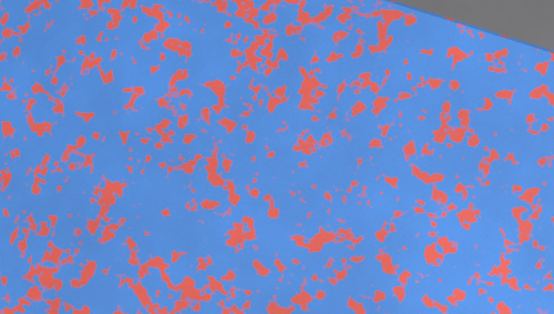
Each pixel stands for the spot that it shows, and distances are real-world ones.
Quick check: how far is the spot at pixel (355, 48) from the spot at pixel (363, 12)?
They're about 1.8 centimetres apart.
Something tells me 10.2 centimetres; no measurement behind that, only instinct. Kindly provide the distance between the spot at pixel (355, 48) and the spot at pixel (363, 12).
The distance is about 1.8 centimetres.
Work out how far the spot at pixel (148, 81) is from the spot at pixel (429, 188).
roughly 13.8 centimetres
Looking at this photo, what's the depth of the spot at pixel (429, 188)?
Estimated at 37.6 centimetres.
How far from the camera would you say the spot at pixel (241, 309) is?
About 37.1 centimetres from the camera.
